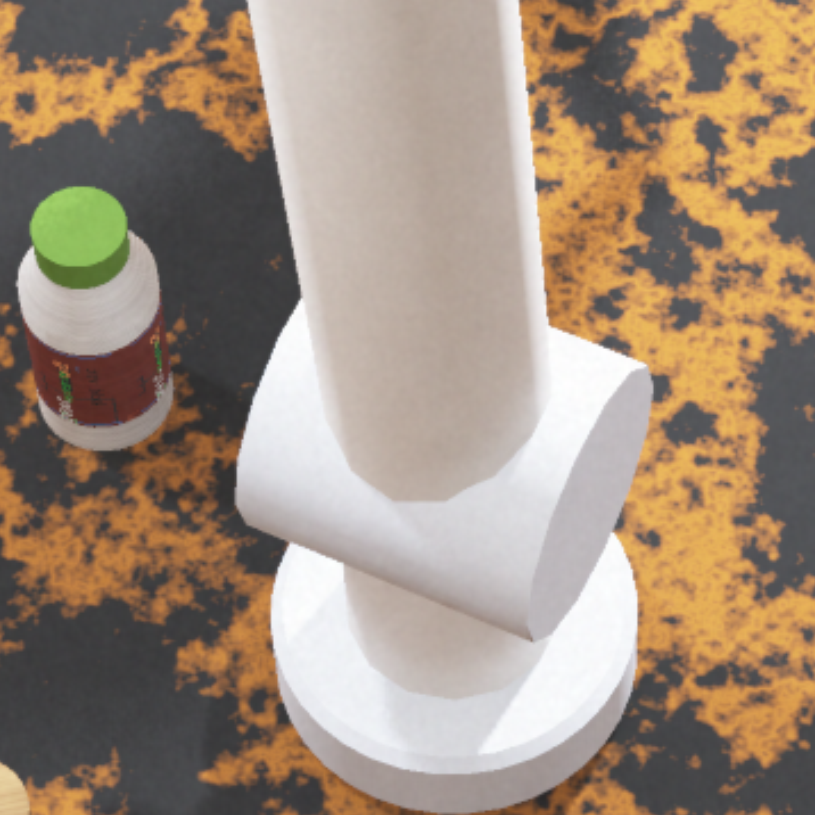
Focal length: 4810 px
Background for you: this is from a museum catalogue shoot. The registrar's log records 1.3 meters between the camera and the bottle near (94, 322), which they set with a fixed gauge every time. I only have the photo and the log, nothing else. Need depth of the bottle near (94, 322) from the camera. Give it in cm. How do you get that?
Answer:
Distance from the camera ≈ 130.0 cm (as stated)
So the depth is 130.0 cm.
